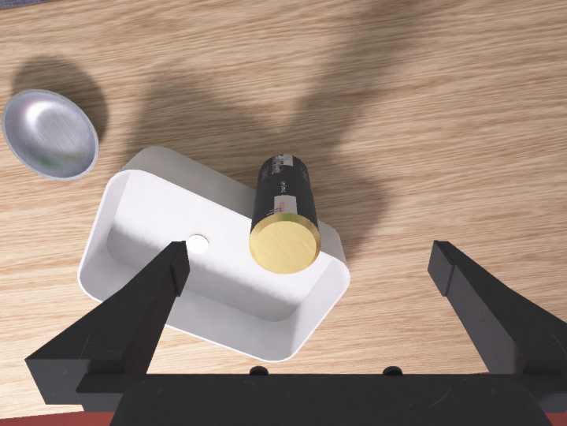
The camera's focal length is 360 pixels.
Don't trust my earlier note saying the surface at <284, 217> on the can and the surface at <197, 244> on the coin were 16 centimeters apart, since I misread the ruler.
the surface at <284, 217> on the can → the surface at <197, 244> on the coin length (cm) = 19.1
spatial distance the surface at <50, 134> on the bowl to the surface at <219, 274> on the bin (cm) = 22.7
